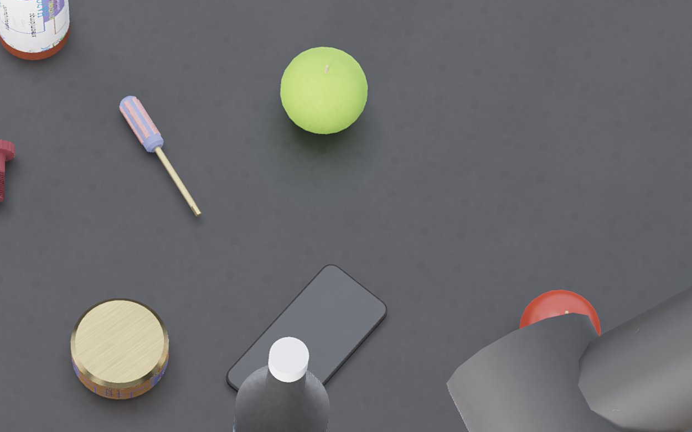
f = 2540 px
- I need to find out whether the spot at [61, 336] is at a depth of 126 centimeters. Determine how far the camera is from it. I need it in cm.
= 225
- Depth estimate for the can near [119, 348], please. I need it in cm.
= 221
